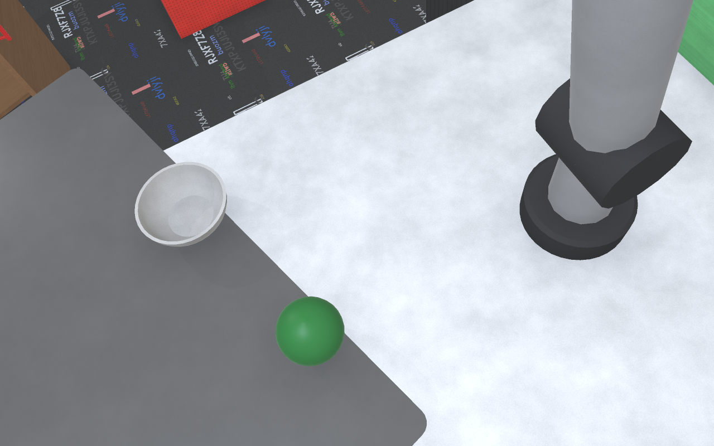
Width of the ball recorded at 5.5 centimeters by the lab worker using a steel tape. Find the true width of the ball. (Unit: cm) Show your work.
True size = 5.5 cm (given)
Answer: 5.5 cm
